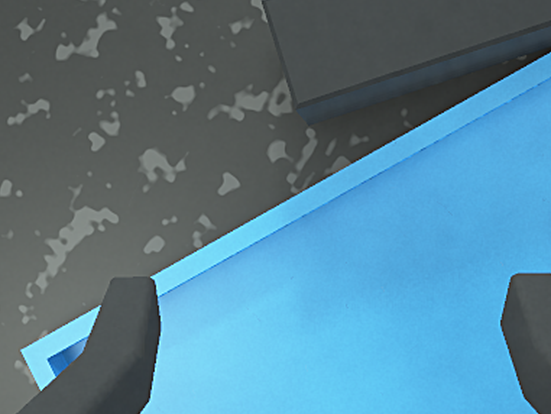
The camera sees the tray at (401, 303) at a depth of 23 cm.
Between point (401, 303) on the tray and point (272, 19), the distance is 9 cm.
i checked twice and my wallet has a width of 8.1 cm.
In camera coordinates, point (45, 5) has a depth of 25 cm.
